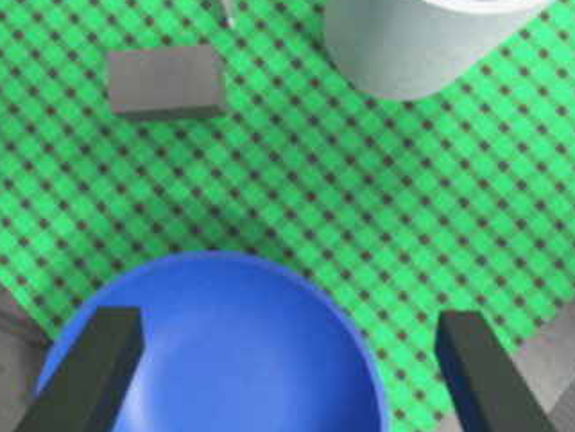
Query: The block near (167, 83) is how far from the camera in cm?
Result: 20.5 cm
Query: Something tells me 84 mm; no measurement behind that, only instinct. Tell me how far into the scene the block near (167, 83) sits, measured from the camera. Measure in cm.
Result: 20.5 cm
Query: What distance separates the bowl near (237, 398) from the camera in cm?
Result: 23.5 cm
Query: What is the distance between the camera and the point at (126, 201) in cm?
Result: 23.8 cm
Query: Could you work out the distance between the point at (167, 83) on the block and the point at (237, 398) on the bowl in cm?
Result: 13.7 cm
